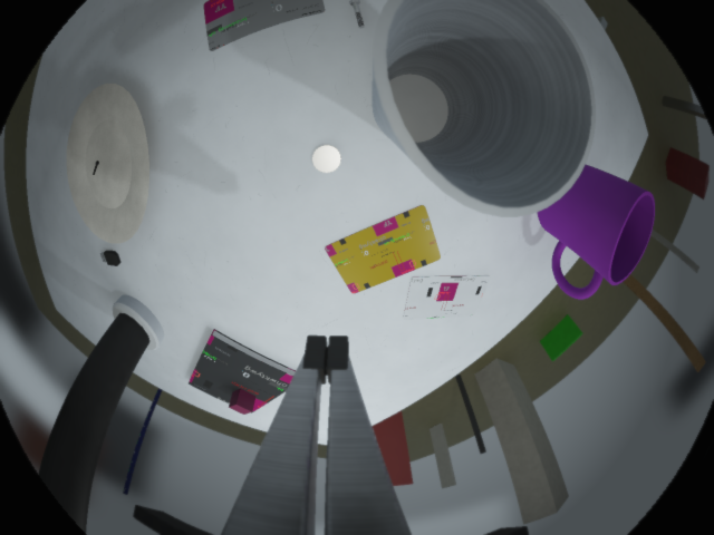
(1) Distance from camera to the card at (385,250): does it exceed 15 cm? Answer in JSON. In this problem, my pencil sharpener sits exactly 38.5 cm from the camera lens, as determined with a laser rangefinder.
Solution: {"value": true}
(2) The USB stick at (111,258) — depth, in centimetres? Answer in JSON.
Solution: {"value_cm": 16.8}
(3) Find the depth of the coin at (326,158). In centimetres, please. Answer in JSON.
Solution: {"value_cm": 14.8}
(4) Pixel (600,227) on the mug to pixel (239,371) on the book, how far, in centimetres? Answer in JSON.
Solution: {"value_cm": 40.2}
